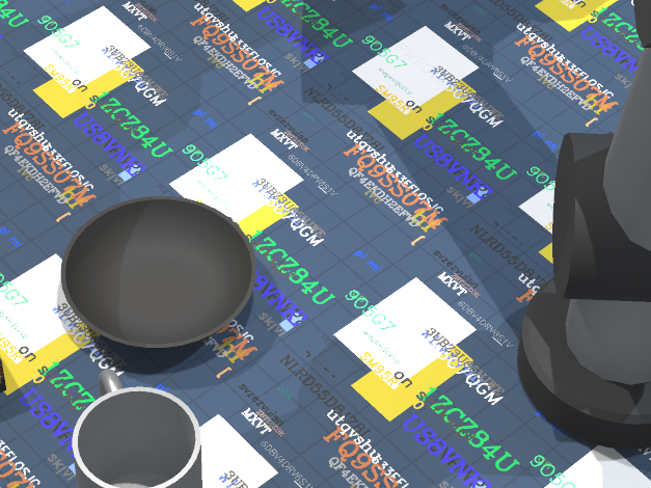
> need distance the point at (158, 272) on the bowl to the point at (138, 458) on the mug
155 millimeters
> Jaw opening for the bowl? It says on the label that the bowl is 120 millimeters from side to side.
120 millimeters
